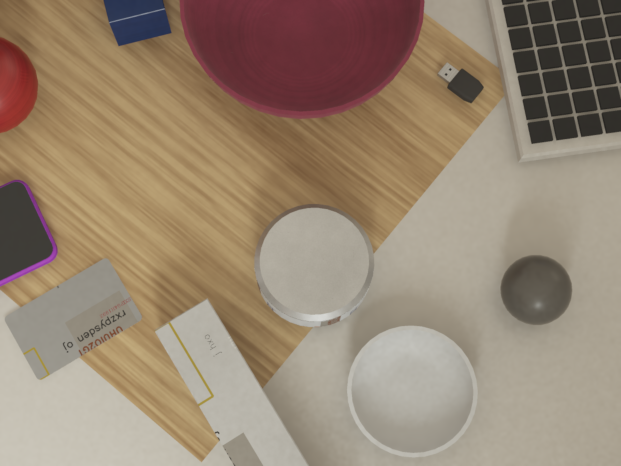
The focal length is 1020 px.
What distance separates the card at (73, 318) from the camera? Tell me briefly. Looks like 74.2 cm.
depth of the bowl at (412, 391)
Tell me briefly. Approximately 73 cm.
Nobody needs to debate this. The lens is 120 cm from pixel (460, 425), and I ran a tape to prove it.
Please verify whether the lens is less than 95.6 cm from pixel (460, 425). No.
